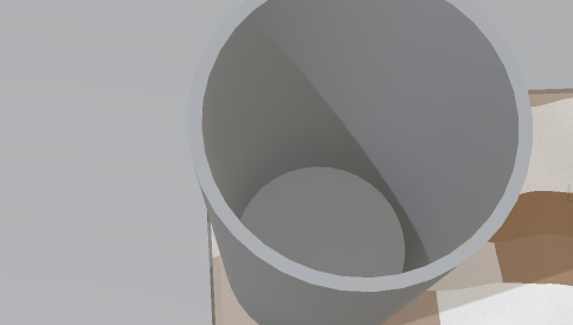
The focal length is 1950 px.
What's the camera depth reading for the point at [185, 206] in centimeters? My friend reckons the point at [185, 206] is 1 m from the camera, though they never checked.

About 146.1 centimeters

